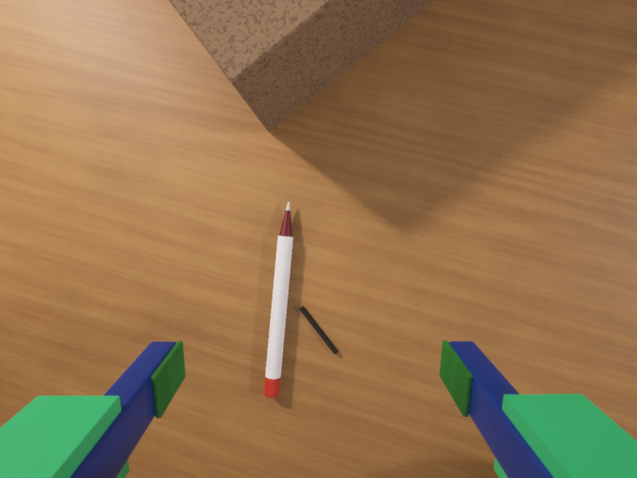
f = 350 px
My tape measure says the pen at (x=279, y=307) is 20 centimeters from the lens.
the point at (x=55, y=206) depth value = 22 centimeters
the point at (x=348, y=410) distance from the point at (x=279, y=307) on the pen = 7 centimeters
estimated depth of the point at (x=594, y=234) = 19 centimeters
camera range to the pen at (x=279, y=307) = 20 centimeters
